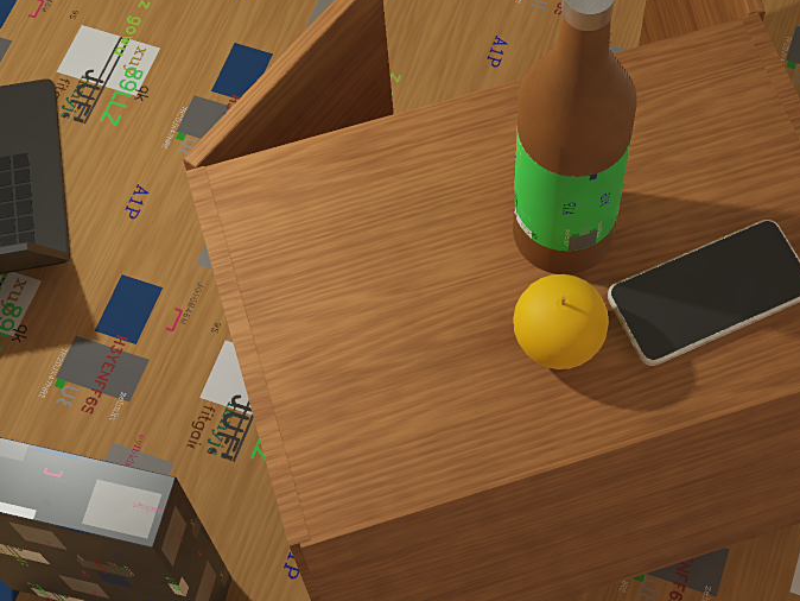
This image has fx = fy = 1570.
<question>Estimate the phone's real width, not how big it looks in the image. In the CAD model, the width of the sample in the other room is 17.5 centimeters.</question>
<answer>Just about 6.7 centimeters.</answer>
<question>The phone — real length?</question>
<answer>Around 14.1 centimeters, longest side.</answer>
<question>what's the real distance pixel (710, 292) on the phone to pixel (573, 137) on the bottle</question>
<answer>~21.7 centimeters</answer>
